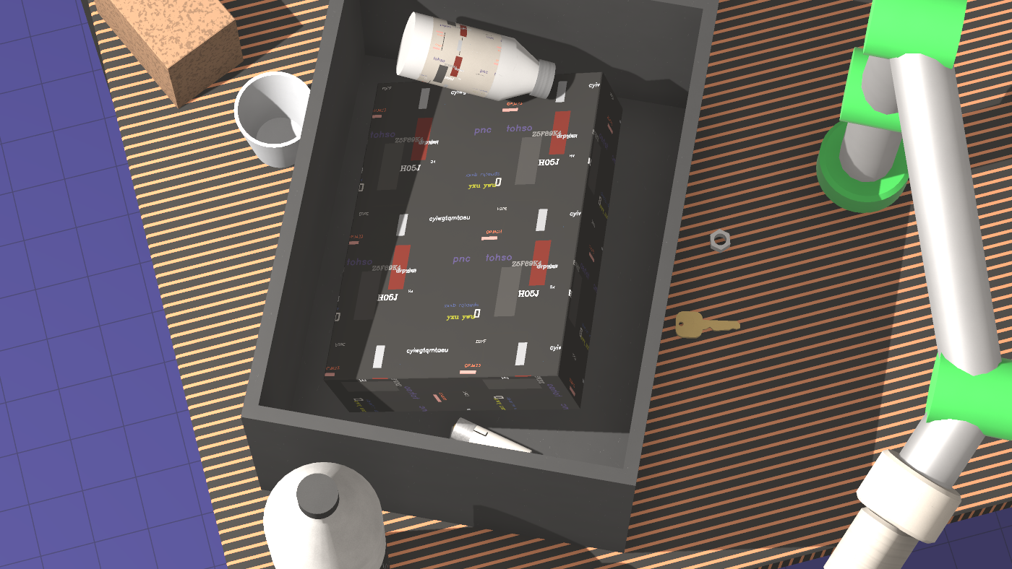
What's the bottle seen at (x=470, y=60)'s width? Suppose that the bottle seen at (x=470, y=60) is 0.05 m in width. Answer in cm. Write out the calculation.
Physical size = 5.0 cm (from the question)
No estimate is needed, so the answer is 5.0 cm.
